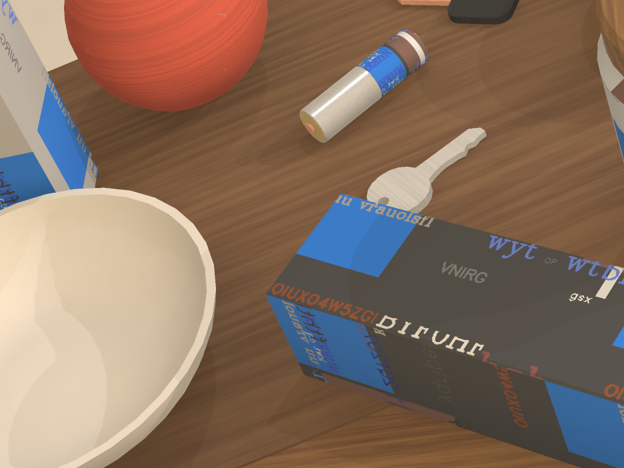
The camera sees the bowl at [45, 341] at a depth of 0.626 m.
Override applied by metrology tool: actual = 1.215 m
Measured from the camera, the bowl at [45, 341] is 1.215 m away.
